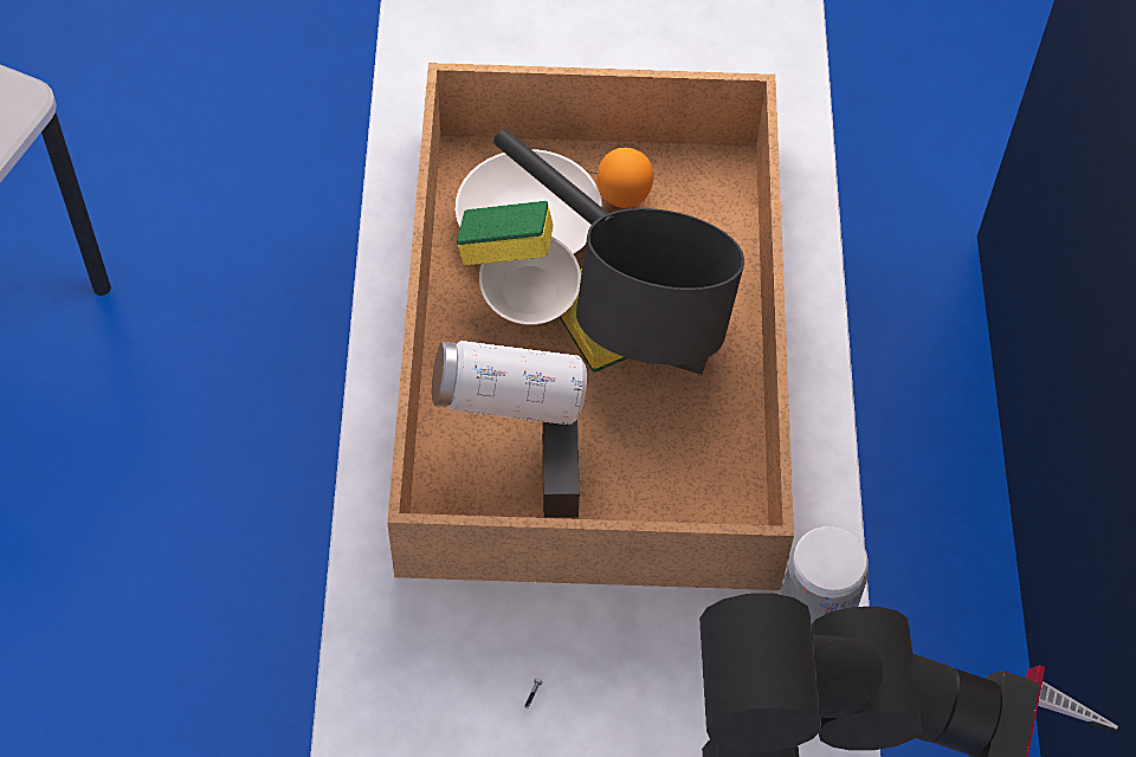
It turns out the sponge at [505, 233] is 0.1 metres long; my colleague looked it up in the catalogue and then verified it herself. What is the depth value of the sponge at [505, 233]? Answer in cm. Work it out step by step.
True size = 10.0 cm (your figure)
Edges: (456, 238), (552, 228)
Size in pixels = √((552 - 456)² + (238 - 228)²) = 97 px
Focal length ≈ 1920 px
Depth = focal length · true size / size in pixels = 1920 · 10.0 / 97 = 197.9 cm
